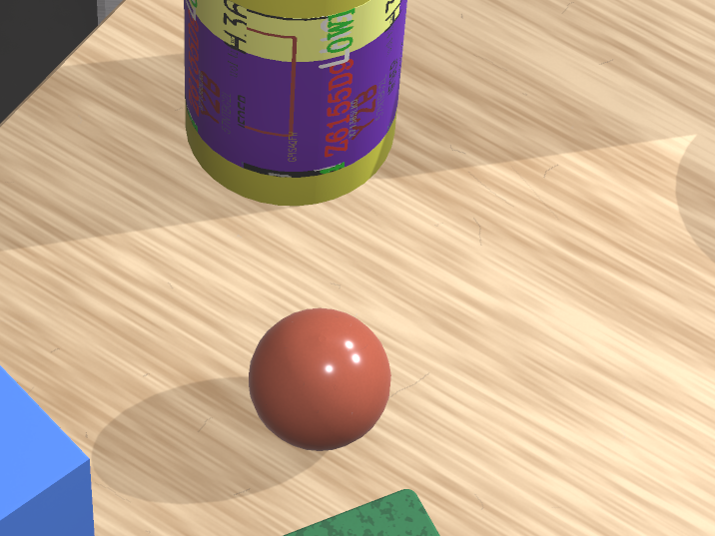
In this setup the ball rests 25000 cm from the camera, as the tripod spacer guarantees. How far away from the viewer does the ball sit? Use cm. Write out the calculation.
25000 cm can't be right, so I'll go by the picture.
Actual size ≈ 4.2 cm
Edge pixels: (249, 379), (389, 379)
Size in pixels = 389 − 249 = 140 px
Focal length ≈ 2750 px
Depth = focal length × actual size ÷ size in pixels = 2750 × 4.2 ÷ 140 = 82.5 cm
